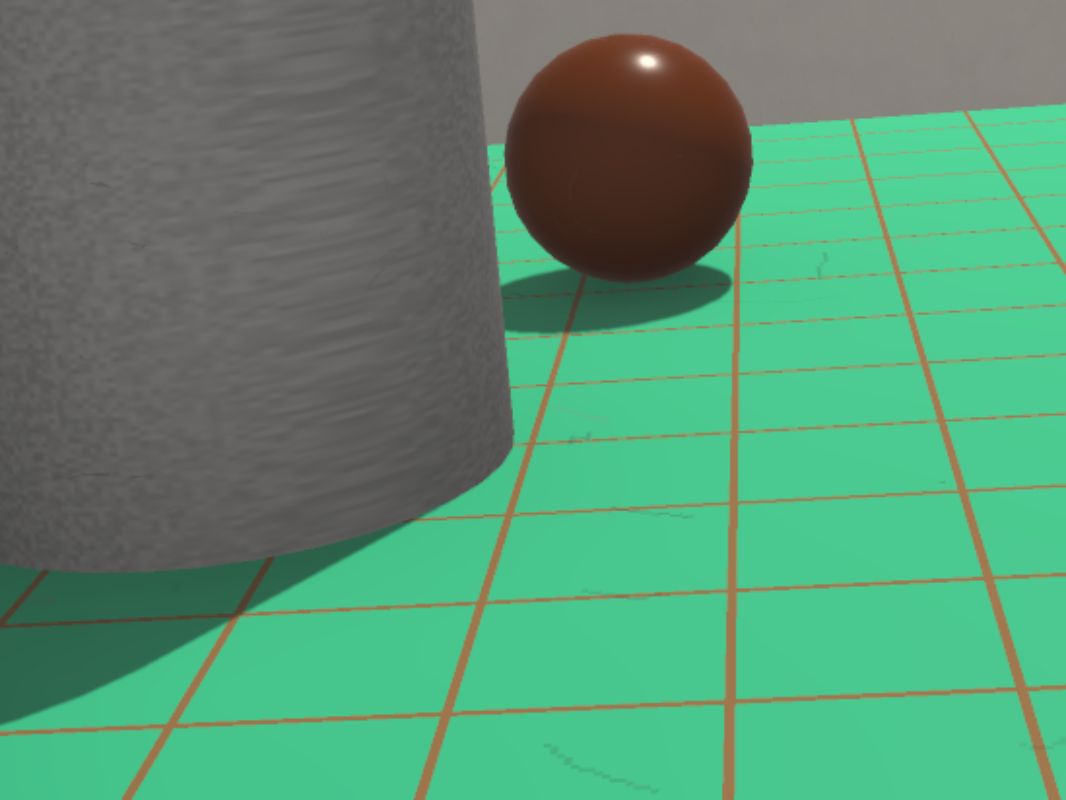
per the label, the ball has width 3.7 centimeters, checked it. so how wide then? 3.7 centimeters
